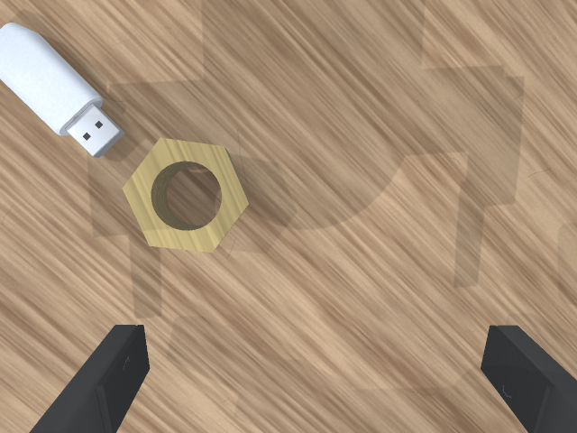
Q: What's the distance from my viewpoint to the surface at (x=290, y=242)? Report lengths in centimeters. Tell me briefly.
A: Depth: 12.1 centimetres.
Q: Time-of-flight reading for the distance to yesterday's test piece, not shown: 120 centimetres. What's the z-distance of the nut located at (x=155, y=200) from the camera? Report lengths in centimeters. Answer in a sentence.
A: The depth is 10.3 centimetres.
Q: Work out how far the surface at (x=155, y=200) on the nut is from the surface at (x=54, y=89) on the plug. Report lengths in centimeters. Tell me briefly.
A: Roughly 4.6 centimetres.
